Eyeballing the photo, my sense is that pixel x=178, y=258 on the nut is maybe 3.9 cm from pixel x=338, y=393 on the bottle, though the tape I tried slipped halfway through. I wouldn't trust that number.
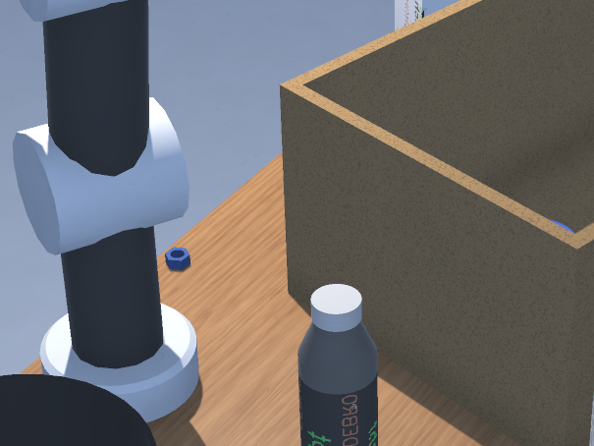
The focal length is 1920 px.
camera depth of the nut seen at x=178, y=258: 137.9 cm.
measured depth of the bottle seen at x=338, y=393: 113.8 cm.
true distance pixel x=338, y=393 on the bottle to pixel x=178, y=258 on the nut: 27.6 cm.
